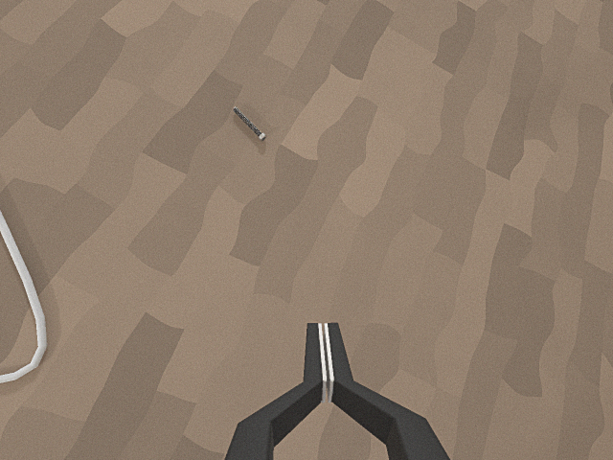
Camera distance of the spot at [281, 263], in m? About 0.206 m.
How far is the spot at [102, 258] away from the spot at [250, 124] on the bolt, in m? The distance is about 0.133 m.
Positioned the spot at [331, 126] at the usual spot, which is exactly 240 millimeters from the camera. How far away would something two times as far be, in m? That comes to 0.48 m.
